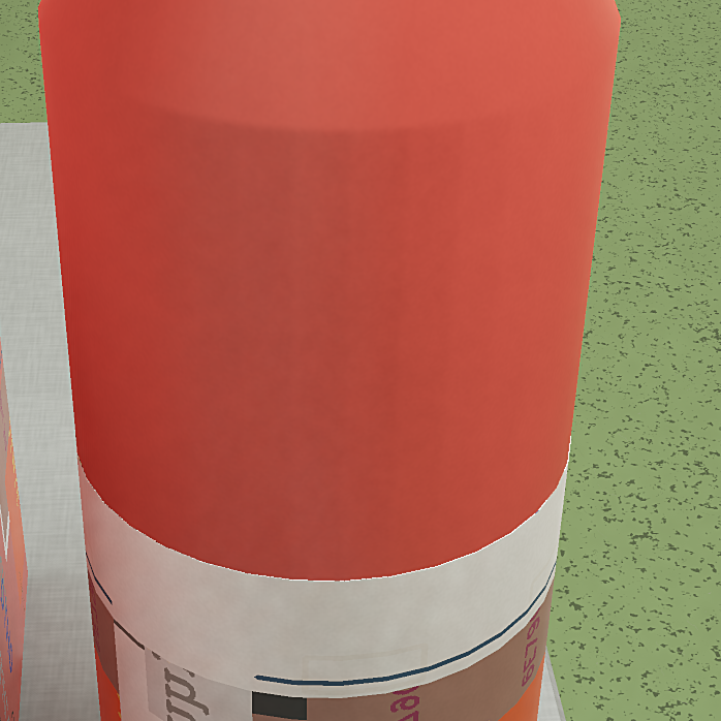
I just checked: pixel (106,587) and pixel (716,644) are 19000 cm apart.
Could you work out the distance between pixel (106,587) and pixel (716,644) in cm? It looks closer to 129.6 cm, so I'd double-check that 19000 cm.
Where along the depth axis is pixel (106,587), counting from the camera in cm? 28.9 cm.
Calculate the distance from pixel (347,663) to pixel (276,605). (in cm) 1.7 cm.
